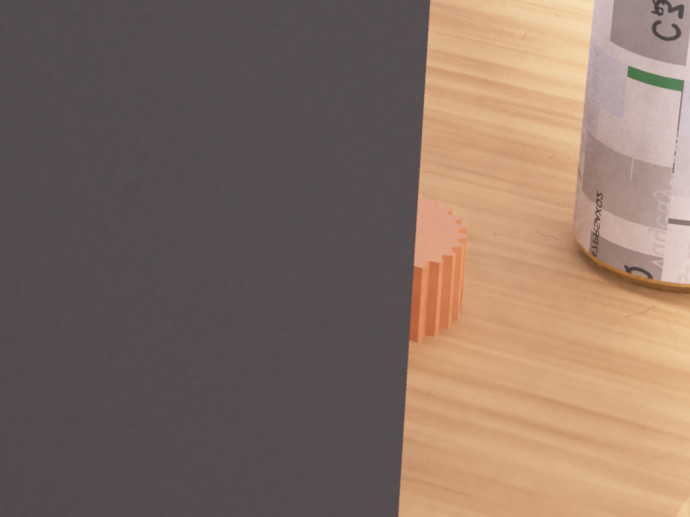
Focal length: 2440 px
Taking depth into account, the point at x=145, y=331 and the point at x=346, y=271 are 3 cm apart.
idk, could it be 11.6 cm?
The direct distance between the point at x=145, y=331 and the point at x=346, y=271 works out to 3 cm.
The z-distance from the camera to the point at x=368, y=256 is 34.5 cm.
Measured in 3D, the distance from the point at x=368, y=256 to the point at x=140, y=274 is 3.2 cm.
